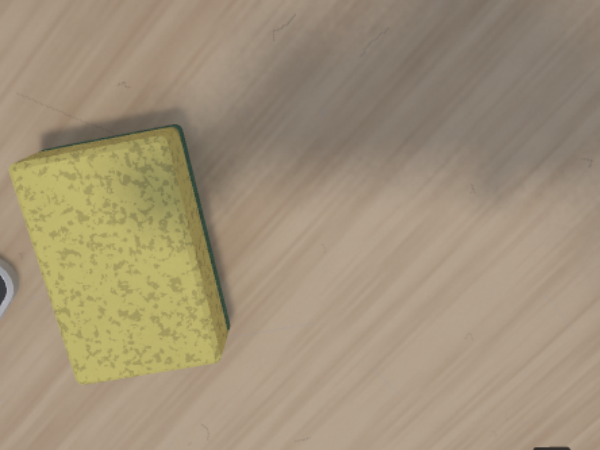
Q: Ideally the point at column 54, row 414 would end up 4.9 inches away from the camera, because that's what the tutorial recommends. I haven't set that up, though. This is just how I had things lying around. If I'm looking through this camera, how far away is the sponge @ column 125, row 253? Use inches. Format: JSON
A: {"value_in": 9.3}
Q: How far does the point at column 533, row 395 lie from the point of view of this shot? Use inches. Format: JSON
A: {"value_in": 11.1}
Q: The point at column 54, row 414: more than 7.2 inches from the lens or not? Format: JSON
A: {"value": true}
